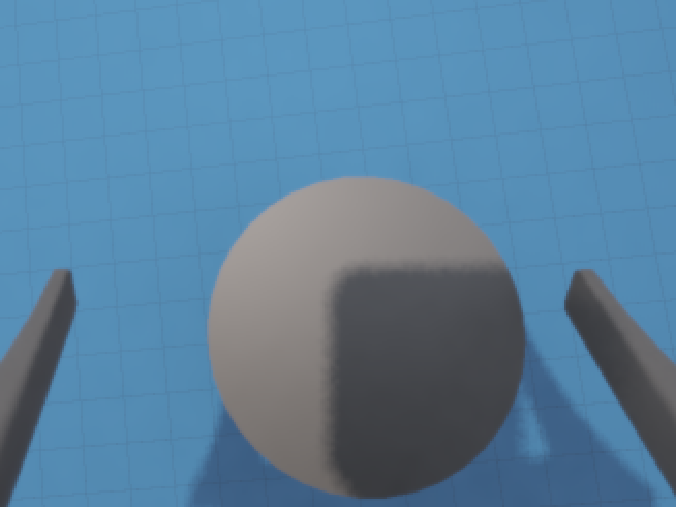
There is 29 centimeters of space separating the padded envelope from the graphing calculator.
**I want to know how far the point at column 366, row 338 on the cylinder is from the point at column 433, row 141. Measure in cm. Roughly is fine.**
Approx. 10 centimeters

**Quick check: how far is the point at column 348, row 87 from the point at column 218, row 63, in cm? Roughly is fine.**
Approx. 4 centimeters

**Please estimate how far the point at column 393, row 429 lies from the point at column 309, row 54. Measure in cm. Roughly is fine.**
Approx. 12 centimeters

